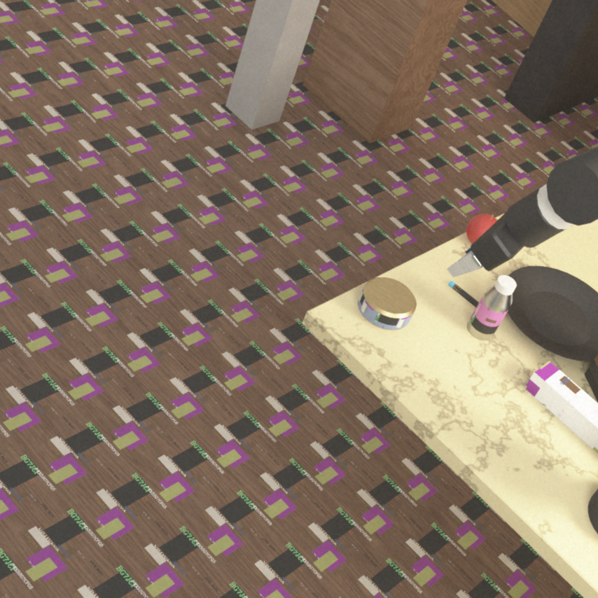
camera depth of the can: 162 centimeters.
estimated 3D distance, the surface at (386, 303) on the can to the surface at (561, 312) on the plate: 34 centimeters.
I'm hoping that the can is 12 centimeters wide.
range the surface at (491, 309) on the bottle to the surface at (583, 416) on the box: 21 centimeters.
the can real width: 8 centimeters.
